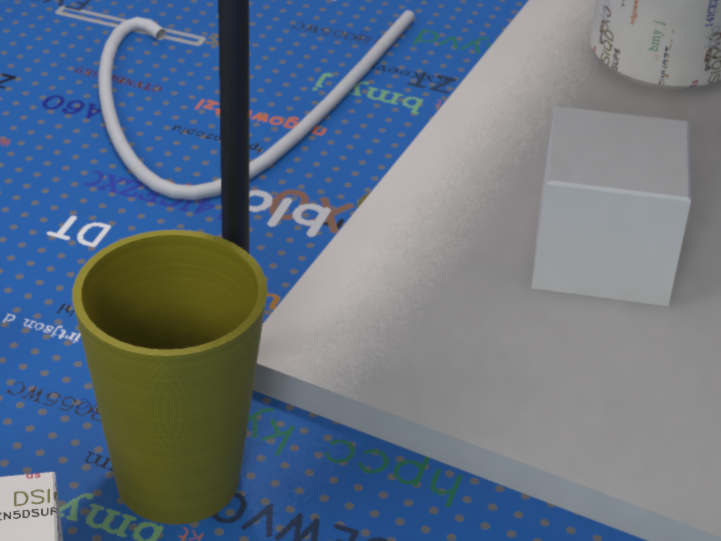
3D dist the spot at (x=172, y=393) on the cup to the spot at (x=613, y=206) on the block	208 mm
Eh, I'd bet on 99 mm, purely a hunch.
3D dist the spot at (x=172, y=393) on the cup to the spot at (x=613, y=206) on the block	208 mm
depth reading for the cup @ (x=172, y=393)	524 mm
